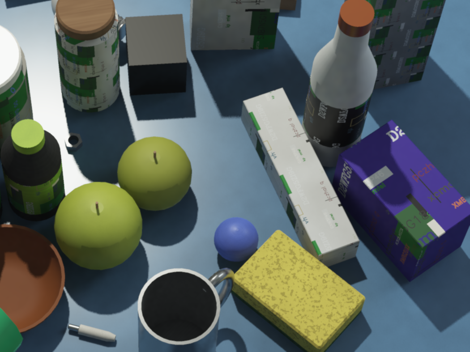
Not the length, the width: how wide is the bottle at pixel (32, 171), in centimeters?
Roughly 6 centimetres.
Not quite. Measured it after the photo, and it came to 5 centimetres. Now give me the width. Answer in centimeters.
5 centimetres.
